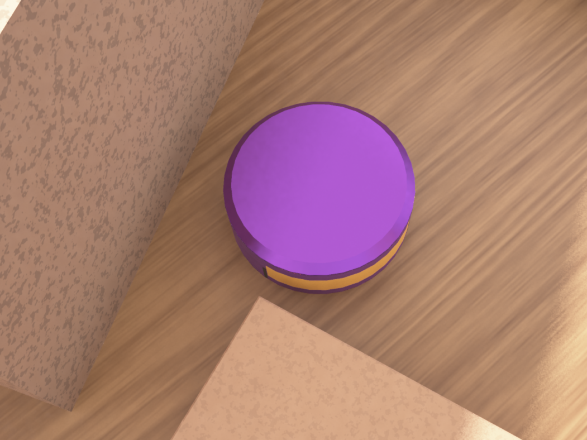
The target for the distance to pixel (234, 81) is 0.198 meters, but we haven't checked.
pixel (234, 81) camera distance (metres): 0.395
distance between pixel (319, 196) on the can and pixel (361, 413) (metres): 0.093
